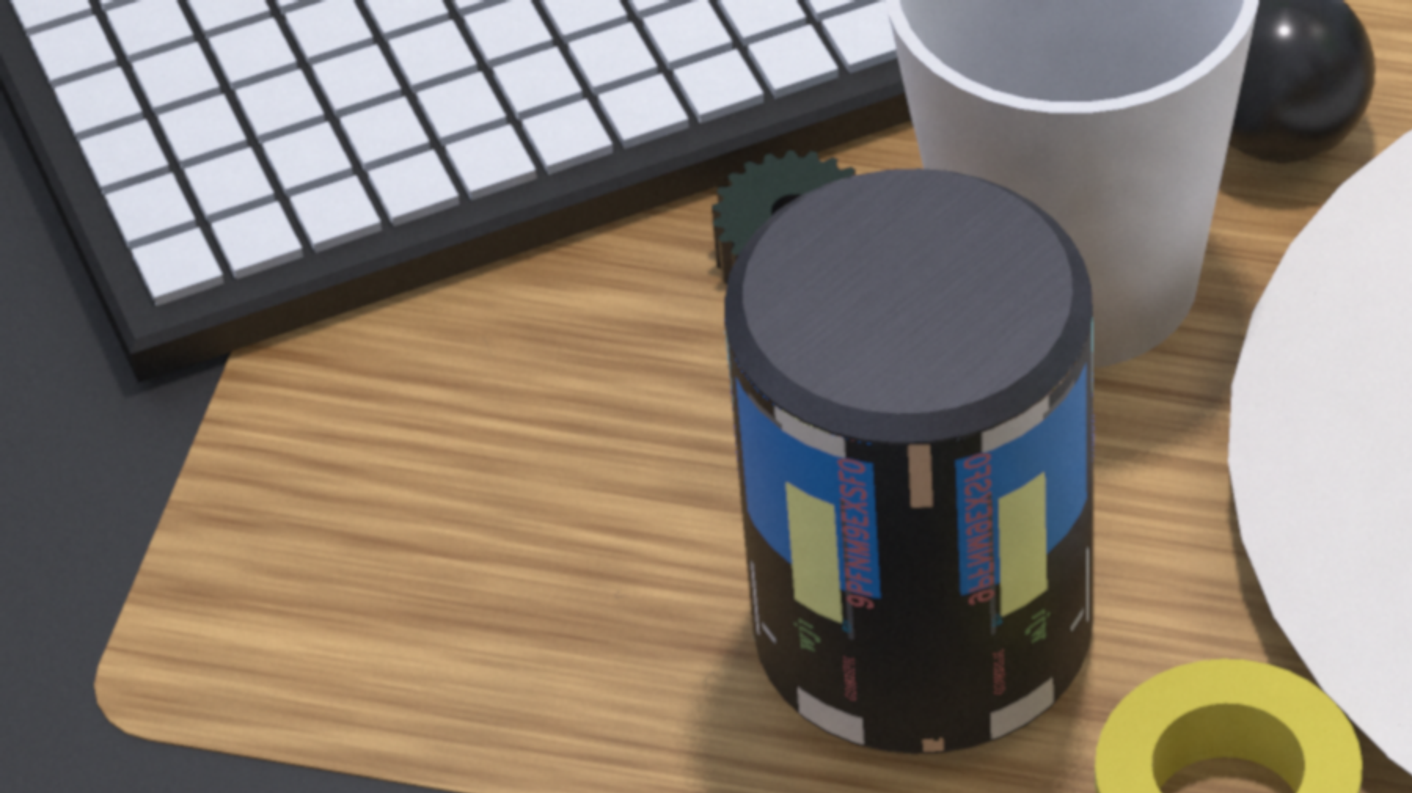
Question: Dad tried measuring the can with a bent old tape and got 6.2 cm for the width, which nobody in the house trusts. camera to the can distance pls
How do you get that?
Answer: Actual size: about 7.2 cm
Edges: (736, 462), (1091, 459)
Size in pixels = sqrt((1091 - 736)^2 + (462 - 459)^2) = 355 px
Focal length: about 4850 px
Distance = focal length * actual size / size in pixels = 4850 * 7.2 / 355 = 98.4 cm
